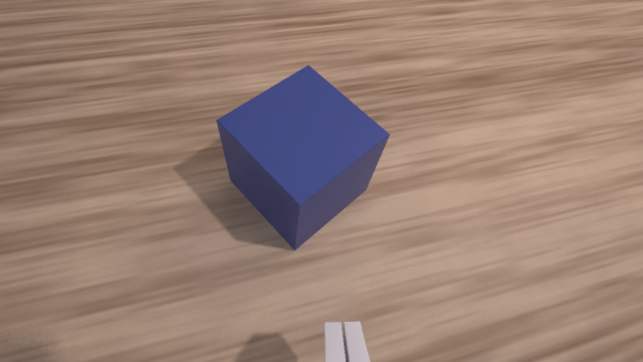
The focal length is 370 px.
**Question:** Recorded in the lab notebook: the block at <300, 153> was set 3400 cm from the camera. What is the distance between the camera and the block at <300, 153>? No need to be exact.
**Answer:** That 3400 cm doesn't fit this picture. I'd estimate 16 cm.

